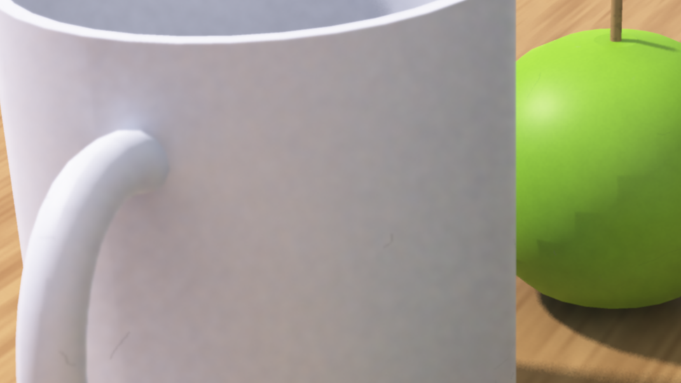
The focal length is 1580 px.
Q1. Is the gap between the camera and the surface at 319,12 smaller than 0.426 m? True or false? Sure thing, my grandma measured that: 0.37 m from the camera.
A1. true

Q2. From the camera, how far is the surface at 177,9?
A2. That's 0.366 m.

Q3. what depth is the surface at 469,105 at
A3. 0.293 m.

